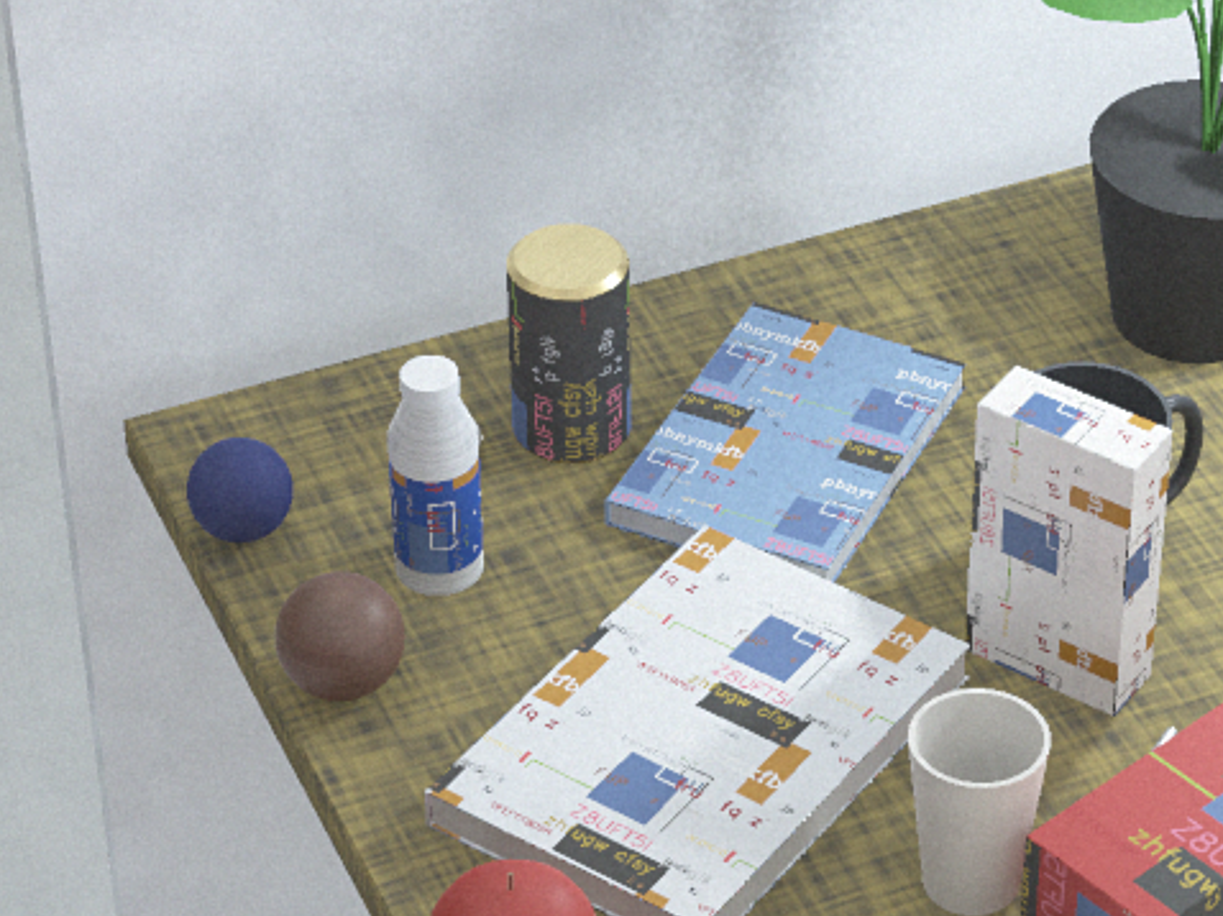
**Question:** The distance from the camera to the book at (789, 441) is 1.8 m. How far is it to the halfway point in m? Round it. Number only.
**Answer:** 0.9

